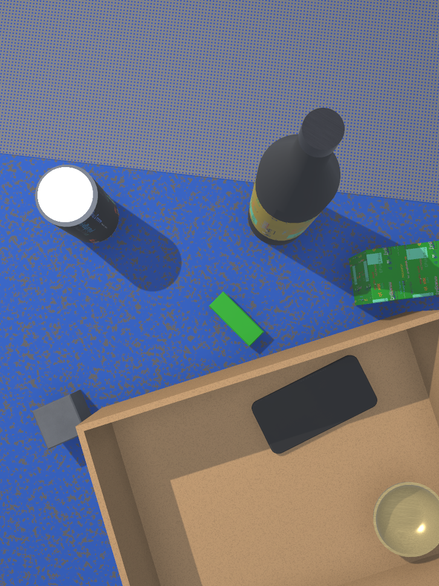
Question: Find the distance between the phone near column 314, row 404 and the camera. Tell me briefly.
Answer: Maybe 64.5 centimeters.

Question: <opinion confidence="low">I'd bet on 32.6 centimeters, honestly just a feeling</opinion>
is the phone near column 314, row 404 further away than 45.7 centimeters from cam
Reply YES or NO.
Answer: YES

